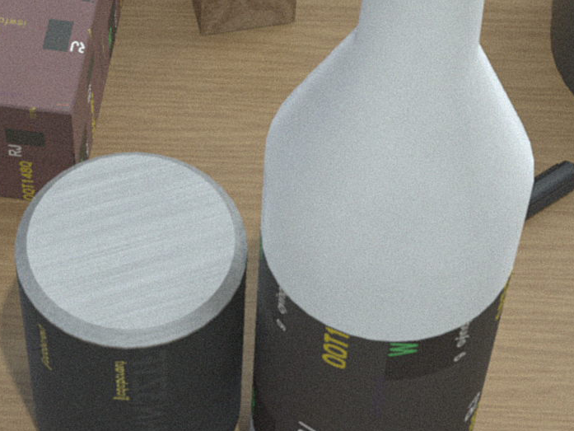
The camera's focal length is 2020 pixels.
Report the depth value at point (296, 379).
61.6 cm
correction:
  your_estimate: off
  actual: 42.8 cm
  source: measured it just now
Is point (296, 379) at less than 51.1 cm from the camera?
yes
